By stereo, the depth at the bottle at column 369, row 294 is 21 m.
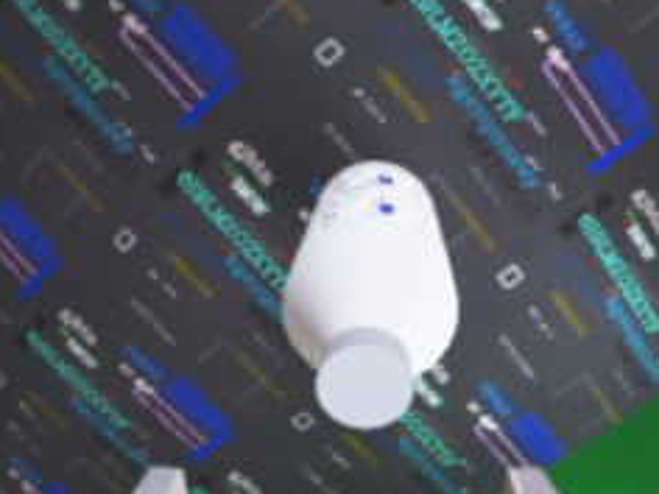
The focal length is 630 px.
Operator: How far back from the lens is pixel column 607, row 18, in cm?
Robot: 31 centimetres.
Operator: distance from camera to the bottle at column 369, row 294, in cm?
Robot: It looks closer to 21 centimetres, so I'd double-check that 21 m.
